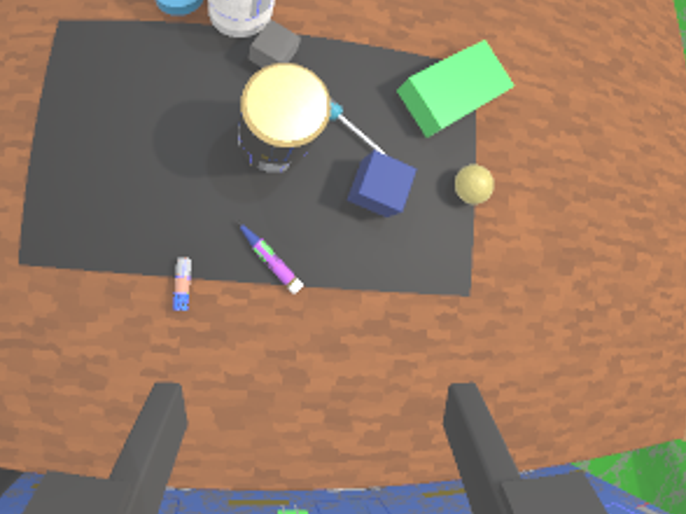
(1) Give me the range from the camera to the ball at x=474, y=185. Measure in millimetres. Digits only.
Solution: 497
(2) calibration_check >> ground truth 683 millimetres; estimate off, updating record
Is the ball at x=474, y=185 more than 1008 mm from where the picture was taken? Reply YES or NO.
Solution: NO
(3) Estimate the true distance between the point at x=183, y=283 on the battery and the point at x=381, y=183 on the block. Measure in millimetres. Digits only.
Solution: 291
